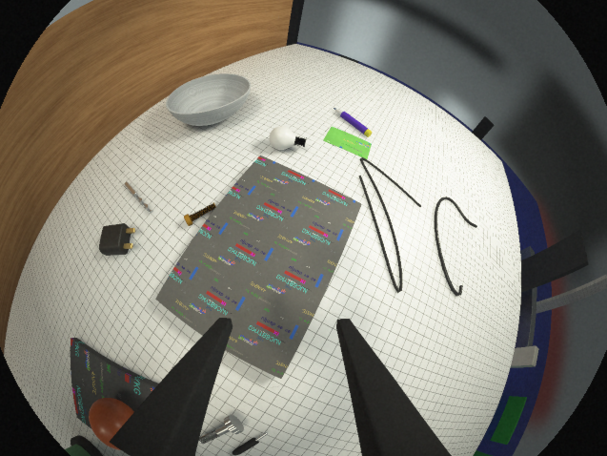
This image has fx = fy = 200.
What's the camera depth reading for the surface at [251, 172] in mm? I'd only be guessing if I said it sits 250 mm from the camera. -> 258 mm
